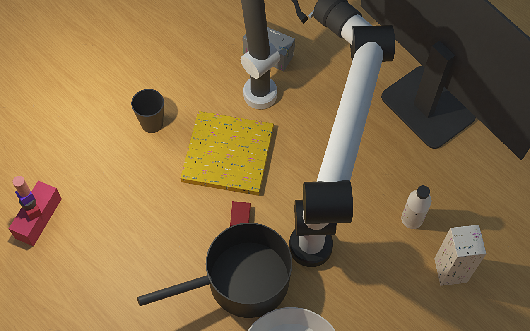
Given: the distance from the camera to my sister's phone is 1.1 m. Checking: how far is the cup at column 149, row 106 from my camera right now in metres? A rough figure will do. about 2.2 m
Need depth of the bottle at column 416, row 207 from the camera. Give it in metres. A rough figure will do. about 2 m
